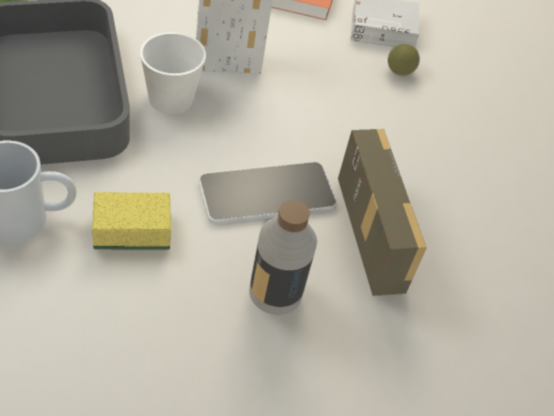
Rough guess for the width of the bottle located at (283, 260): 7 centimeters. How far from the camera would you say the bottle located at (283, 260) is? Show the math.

True size ≈ 5.6 cm
Endpoints: (256, 250), (311, 264)
Apparent size = √((311 − 256)² + (264 − 250)²) = 57 px
Focal length ≈ 840 px
Depth = focal length × true size ÷ apparent size = 840 × 5.6 ÷ 57 = 82.5 cm
